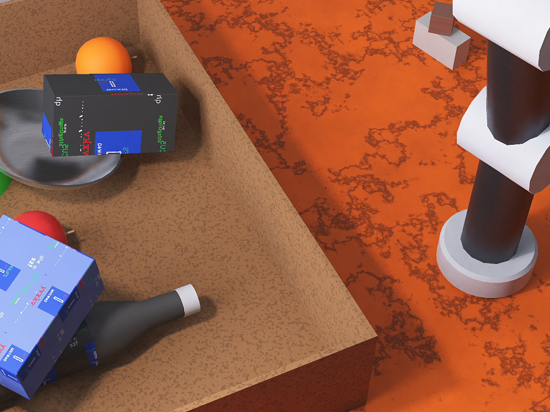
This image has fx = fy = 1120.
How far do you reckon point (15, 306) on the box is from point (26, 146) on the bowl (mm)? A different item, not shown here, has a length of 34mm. ~302mm
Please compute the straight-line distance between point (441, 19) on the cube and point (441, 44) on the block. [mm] ~37mm
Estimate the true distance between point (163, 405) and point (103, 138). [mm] ~307mm
